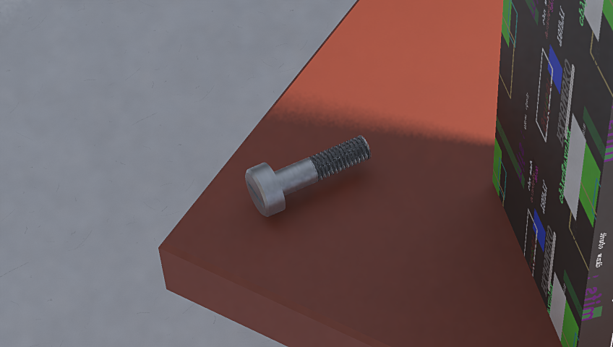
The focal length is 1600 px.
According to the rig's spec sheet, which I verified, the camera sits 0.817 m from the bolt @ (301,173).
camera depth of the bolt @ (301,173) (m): 0.817
